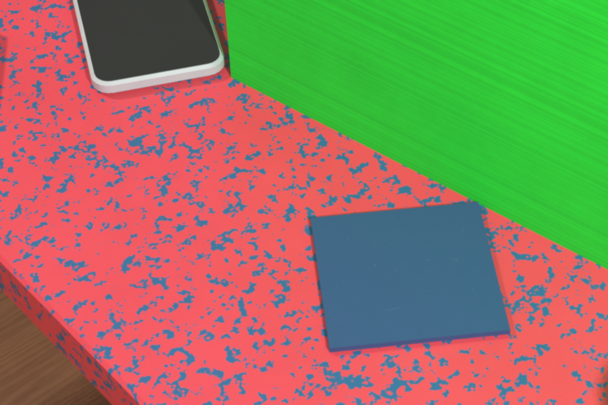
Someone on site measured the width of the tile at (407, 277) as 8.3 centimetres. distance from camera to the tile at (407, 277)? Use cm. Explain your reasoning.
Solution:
True span = 8.3 cm, as given
Endpoints: (320, 285), (494, 267)
Apparent span = √((494 - 320)² + (285 - 267)²) = 175 px
Focal length ≈ 1610 px
Depth = focal length · true span / apparent span = 1610 · 8.3 / 175 = 76.4 cm
